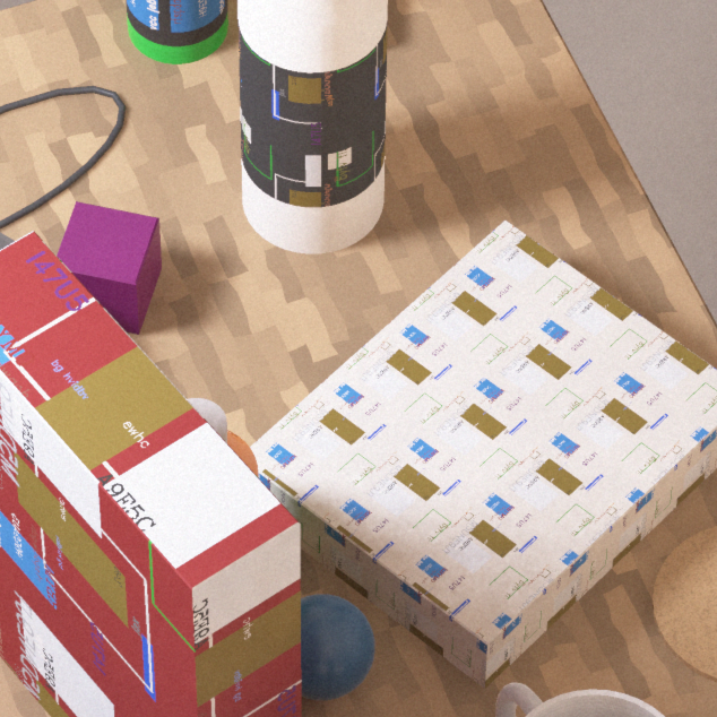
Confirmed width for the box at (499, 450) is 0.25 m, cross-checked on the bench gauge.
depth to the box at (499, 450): 2.73 m.
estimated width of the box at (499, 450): 0.25 m.
